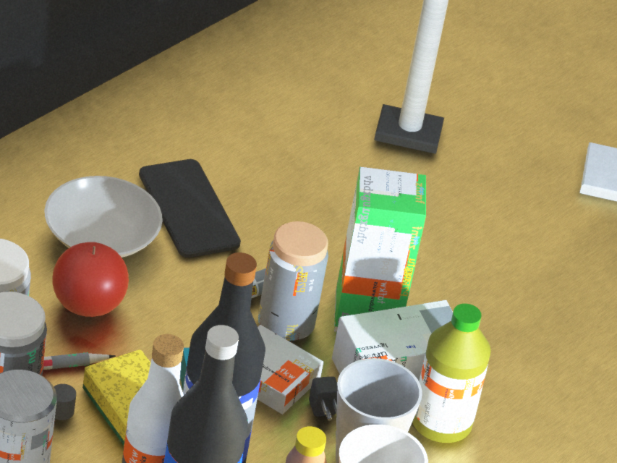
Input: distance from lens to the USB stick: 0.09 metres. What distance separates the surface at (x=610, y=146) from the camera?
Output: 3.56 metres
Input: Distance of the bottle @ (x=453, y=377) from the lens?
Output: 3.08 metres
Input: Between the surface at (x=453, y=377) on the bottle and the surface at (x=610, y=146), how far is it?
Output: 0.58 metres
